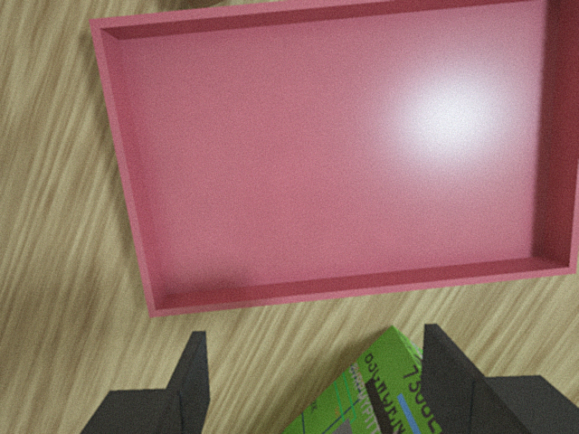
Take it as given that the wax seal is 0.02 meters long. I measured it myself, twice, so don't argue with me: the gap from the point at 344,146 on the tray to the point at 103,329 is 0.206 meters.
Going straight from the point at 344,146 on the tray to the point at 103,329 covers 0.206 meters.
